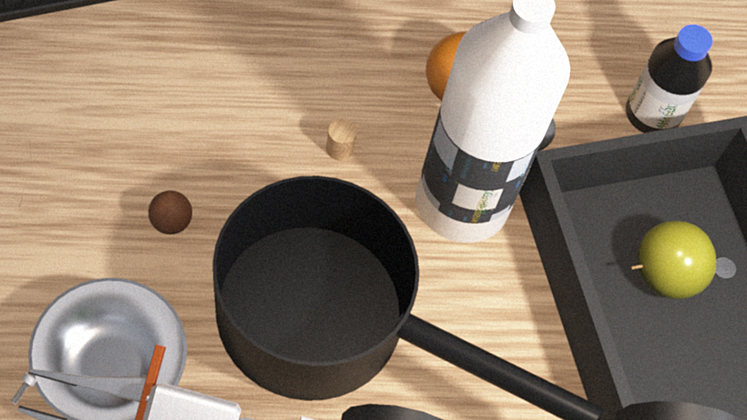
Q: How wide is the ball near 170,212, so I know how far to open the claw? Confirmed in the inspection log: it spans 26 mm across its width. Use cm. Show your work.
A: Real size = 2.6 cm (as stated)
No estimate is needed, so the answer is 2.6 cm.
